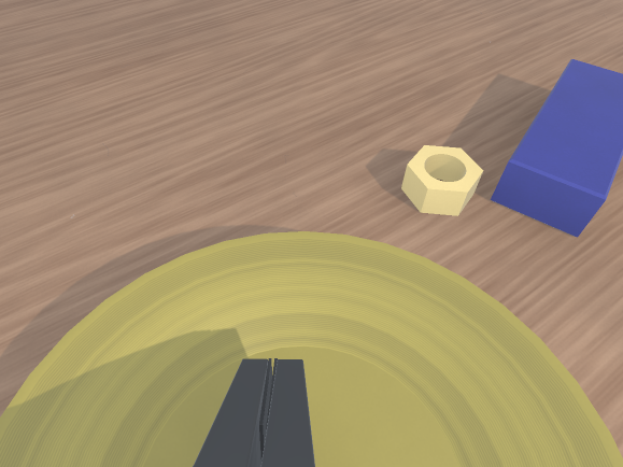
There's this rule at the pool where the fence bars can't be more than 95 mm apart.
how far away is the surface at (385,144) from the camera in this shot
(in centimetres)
20.8 cm

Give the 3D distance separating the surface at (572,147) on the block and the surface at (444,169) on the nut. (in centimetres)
4.7 cm

